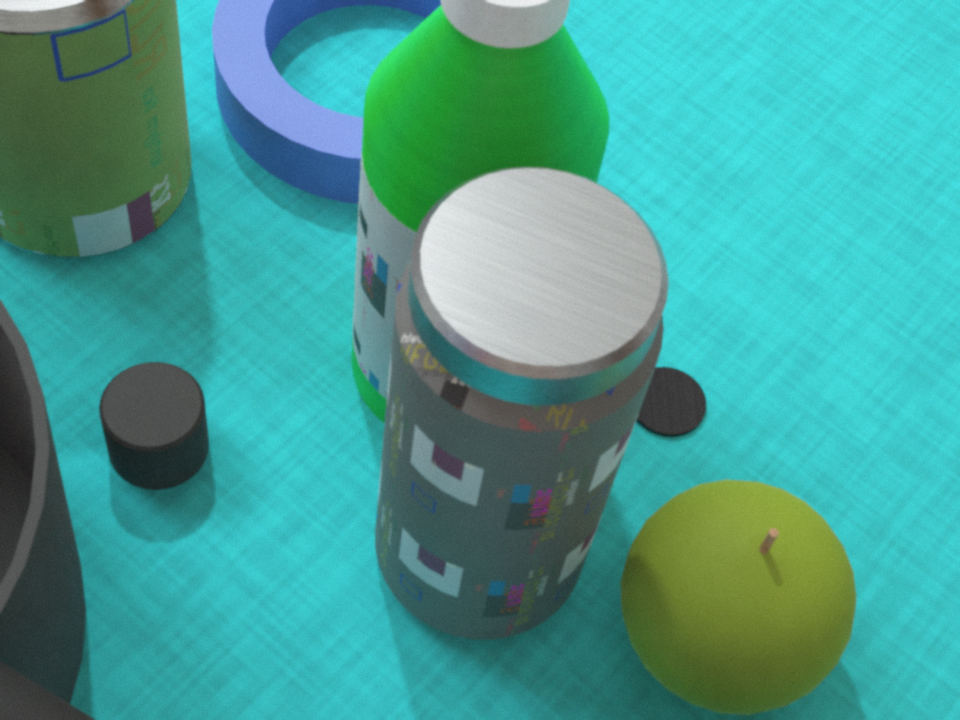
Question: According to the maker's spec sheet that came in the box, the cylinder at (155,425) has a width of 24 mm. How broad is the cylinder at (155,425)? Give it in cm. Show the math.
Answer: Actual span ≈ 2.4 cm (from the question)
No estimate is needed, so the answer is 2.4 cm.
